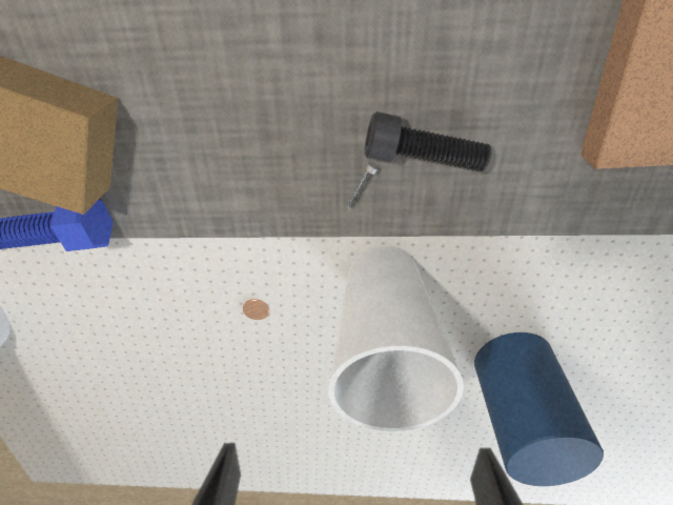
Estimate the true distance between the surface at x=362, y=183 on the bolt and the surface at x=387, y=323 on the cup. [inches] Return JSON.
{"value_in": 3.4}

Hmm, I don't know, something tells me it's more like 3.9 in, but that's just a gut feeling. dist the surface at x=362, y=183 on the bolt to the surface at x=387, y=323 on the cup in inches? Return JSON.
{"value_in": 3.4}

